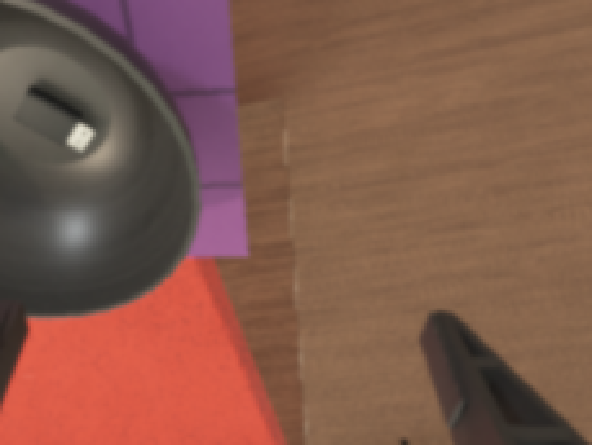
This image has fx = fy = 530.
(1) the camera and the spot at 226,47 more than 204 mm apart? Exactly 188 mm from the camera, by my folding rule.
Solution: no
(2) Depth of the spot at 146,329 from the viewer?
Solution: 300 mm
